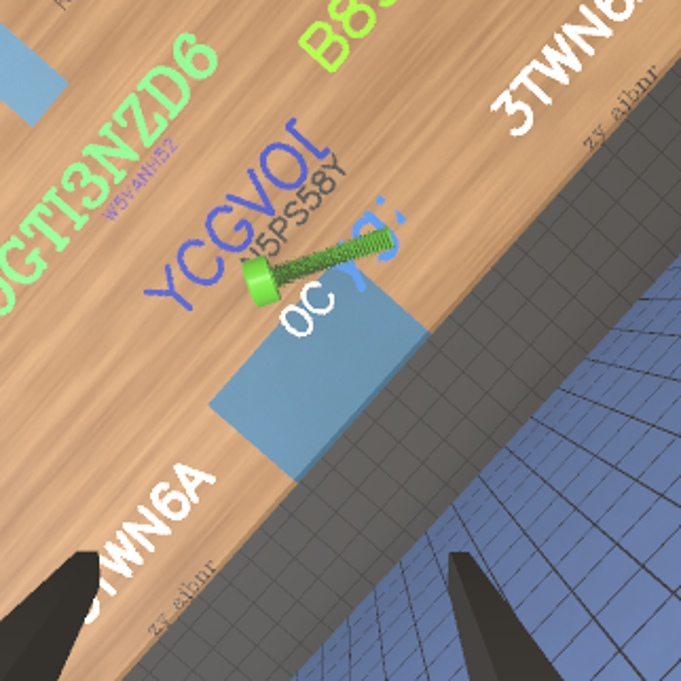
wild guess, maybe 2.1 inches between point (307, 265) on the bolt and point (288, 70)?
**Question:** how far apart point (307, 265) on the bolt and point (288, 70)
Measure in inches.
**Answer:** ~2.5 inches.

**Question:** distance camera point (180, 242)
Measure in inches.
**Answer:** ~9.8 inches.

